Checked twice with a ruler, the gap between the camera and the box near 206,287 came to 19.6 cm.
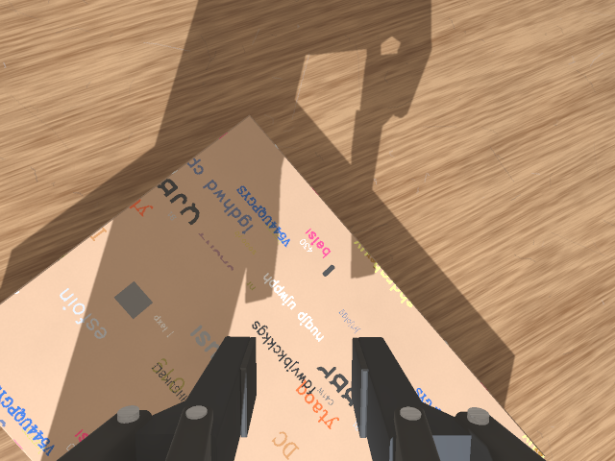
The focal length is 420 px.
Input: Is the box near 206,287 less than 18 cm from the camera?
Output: No
